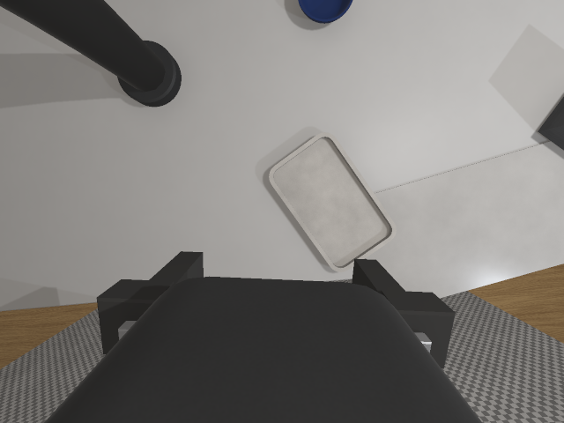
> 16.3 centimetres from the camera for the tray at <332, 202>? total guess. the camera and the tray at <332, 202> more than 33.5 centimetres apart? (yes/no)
Yes
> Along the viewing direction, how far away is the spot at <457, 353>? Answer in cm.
63.5 centimetres
